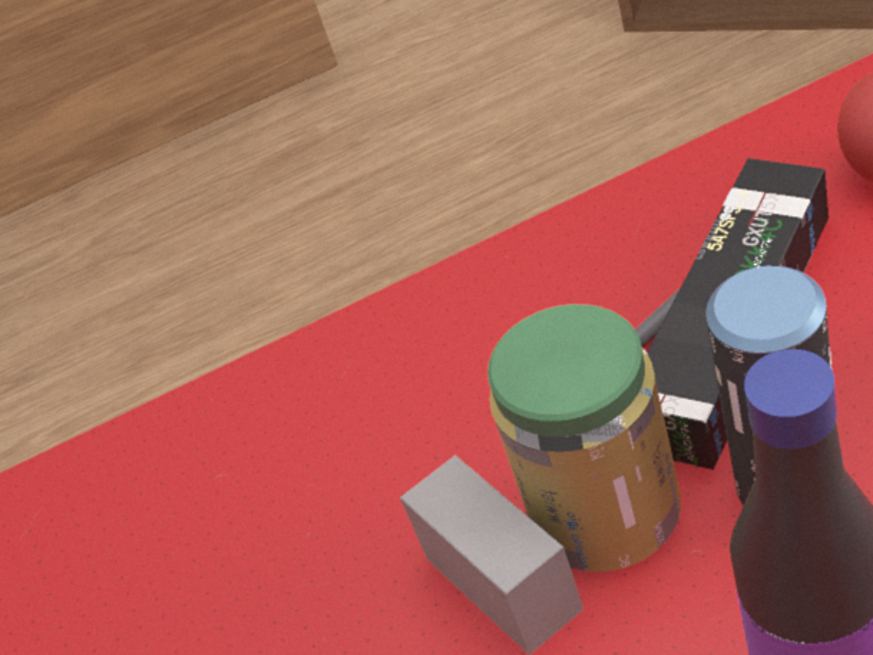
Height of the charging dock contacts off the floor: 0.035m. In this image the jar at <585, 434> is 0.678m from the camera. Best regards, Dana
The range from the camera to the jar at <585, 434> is 0.678m.
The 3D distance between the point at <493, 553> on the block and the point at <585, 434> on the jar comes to 0.076m.
